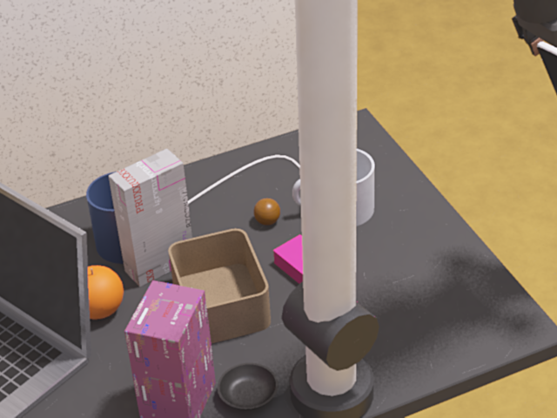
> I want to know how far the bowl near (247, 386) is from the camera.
1.64 m
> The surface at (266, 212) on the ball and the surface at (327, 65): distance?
0.62 m
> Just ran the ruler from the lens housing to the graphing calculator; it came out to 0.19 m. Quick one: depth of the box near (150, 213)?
1.73 m
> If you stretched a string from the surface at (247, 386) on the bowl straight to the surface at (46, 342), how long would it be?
0.28 m
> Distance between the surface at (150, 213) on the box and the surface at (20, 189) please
0.53 m
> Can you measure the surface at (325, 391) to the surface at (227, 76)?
0.81 m
